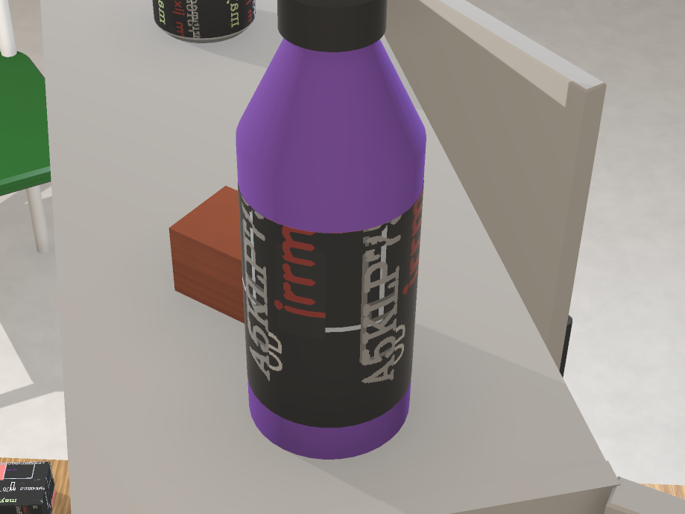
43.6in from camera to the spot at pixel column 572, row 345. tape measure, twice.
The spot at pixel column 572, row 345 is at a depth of 43.6in.
